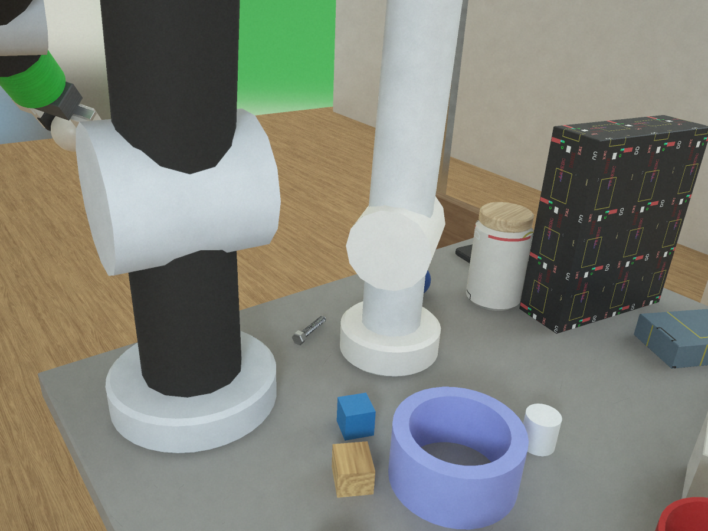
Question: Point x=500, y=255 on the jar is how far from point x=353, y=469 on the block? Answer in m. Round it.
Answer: 0.32 m

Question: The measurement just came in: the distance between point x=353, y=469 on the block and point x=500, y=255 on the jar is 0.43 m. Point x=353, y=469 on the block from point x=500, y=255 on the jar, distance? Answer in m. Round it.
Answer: 0.43 m

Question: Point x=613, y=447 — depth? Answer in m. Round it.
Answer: 0.69 m

